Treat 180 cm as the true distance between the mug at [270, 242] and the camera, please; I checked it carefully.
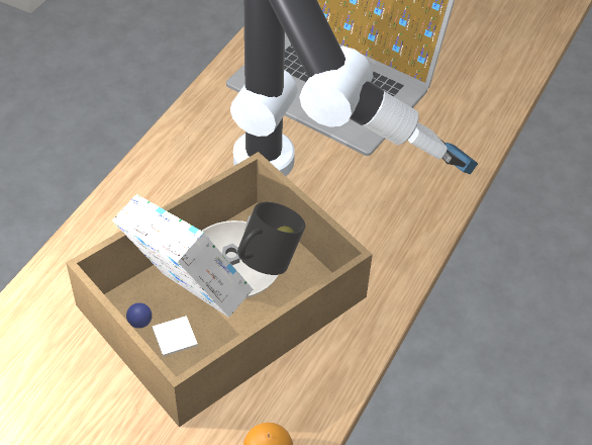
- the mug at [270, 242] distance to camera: 180 cm
